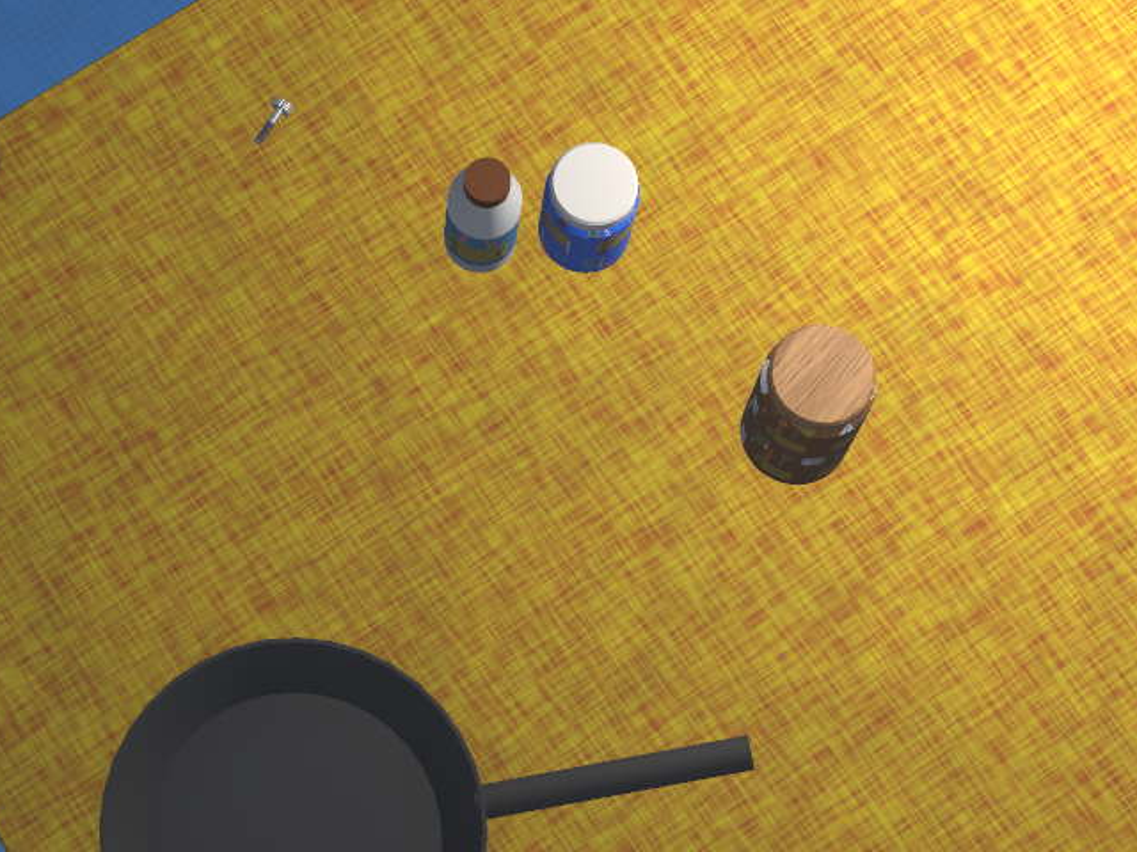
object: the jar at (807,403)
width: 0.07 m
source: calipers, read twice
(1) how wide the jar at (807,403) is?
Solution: 0.07 m
